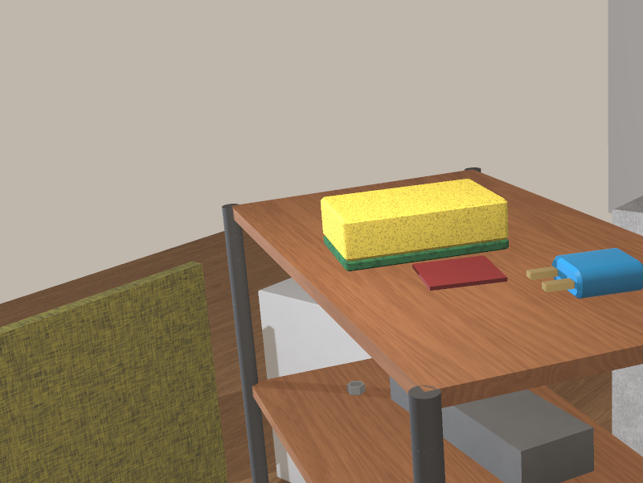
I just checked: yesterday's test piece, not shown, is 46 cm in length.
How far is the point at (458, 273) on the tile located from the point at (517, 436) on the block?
13.5 cm.

